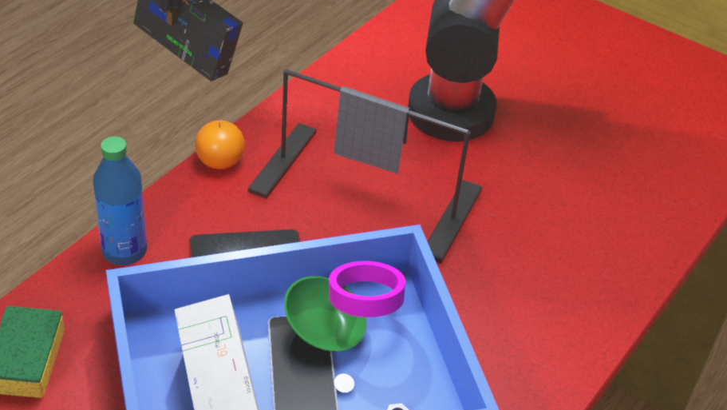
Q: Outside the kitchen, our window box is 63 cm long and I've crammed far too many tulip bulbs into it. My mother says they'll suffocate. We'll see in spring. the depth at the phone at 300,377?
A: Approximately 137 cm
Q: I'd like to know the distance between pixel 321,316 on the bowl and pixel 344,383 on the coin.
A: Approximately 10 cm
